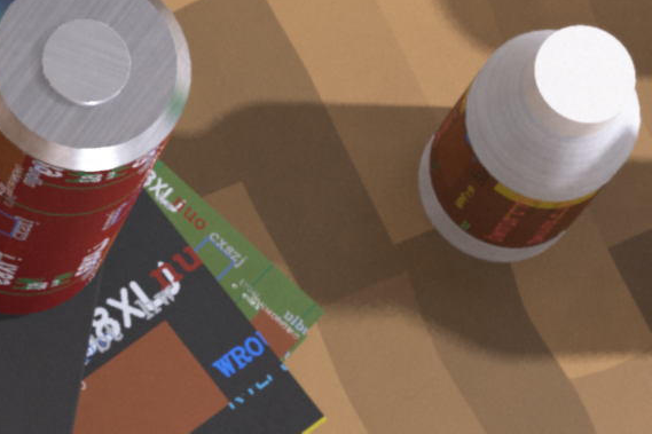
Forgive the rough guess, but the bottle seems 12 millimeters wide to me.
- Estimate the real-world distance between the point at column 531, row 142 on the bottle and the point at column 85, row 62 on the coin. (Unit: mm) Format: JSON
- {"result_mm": 286}
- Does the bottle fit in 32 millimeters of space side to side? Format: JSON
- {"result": false}
